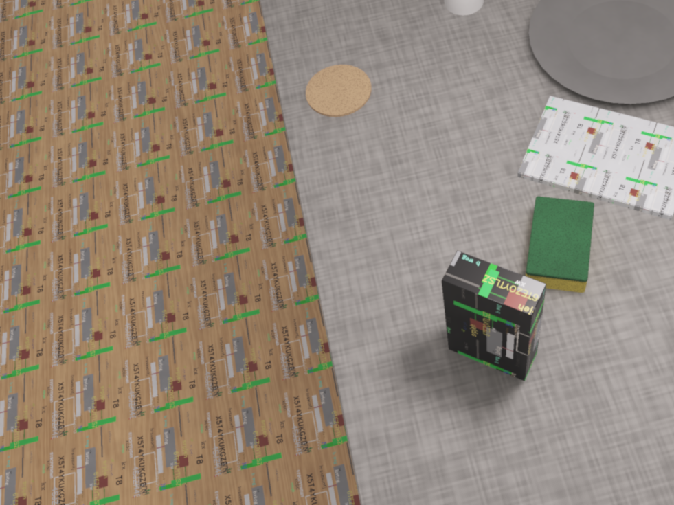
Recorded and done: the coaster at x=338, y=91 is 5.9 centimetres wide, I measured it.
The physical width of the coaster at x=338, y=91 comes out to 5.9 centimetres.
